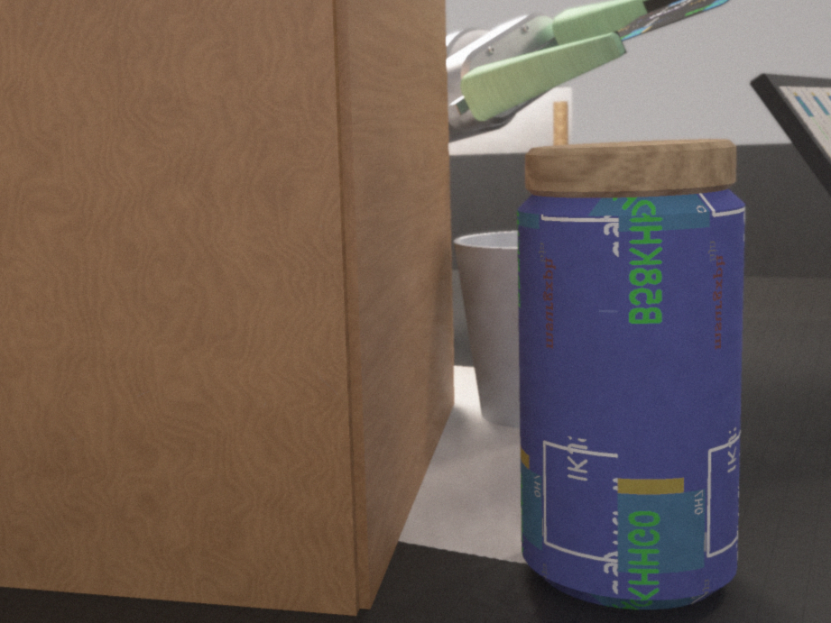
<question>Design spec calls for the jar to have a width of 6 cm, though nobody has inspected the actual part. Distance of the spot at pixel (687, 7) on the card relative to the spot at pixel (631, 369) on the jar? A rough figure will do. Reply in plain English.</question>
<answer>The 3D distance between the spot at pixel (631, 369) on the jar and the spot at pixel (687, 7) on the card comes to 33 cm.</answer>
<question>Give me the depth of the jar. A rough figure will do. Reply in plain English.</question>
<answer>The jar sits 31 cm from the camera.</answer>
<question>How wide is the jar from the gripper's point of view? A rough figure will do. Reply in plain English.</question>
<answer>Width-wise, the jar comes in at 7 cm.</answer>
